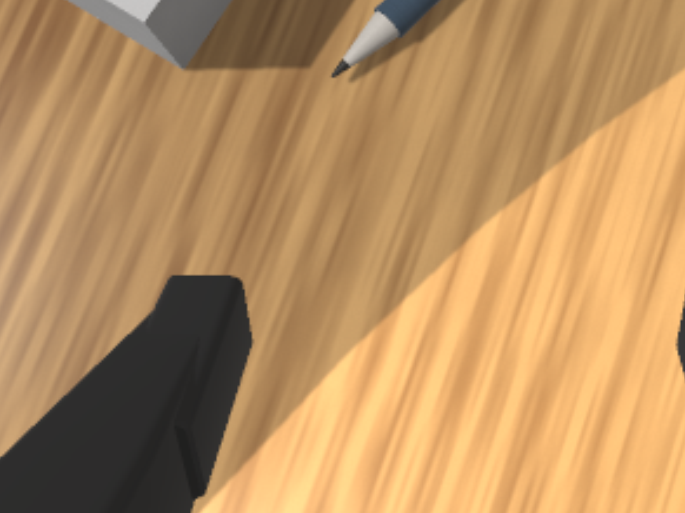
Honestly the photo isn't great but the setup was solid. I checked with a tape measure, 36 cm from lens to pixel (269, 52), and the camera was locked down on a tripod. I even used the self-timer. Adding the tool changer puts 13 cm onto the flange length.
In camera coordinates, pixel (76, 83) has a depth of 36.3 cm.
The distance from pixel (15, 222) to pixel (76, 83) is 5.9 cm.
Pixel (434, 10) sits 35.8 cm from the camera.
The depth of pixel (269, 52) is 36 cm.
